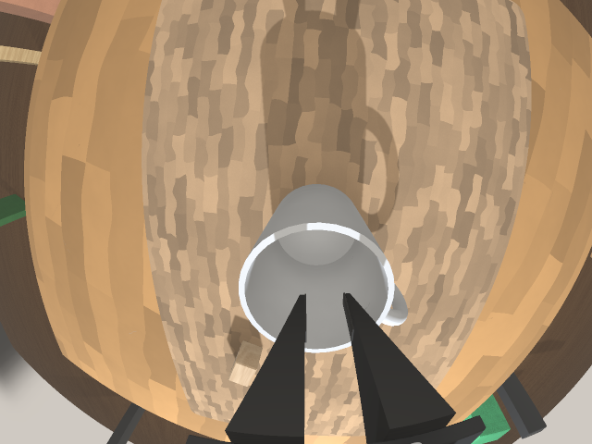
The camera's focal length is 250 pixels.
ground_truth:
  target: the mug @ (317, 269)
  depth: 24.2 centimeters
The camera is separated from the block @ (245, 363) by 26.2 centimeters.
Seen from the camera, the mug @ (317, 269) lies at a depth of 24.2 centimeters.
